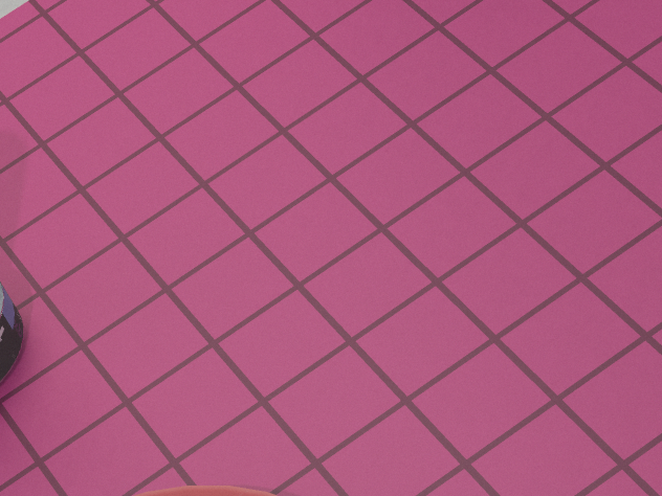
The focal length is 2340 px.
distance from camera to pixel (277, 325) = 115 centimetres
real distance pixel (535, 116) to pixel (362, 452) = 21.7 centimetres
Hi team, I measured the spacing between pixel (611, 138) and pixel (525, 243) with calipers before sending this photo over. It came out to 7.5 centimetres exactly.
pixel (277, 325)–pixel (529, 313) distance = 12.8 centimetres
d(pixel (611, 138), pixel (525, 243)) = 7.5 centimetres
